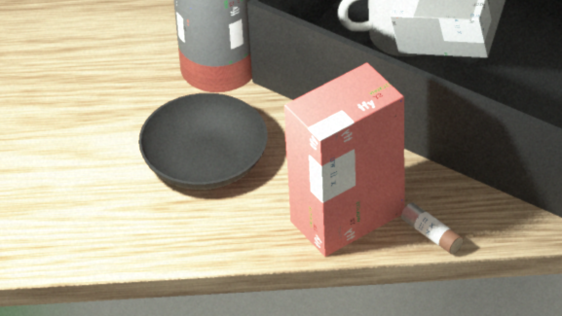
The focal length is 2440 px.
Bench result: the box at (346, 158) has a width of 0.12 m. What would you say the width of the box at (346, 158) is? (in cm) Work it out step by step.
Actual span = 12.0 cm, as given
There's nothing to calculate: the width is 12.0 cm.
